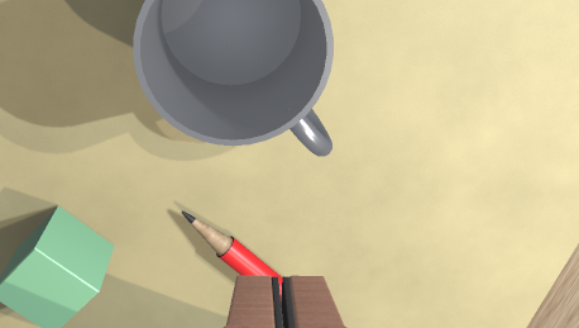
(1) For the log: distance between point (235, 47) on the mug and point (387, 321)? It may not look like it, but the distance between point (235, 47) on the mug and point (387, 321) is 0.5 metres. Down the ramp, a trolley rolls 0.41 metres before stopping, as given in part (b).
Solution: From point (235, 47) on the mug to point (387, 321) it is 0.5 metres.
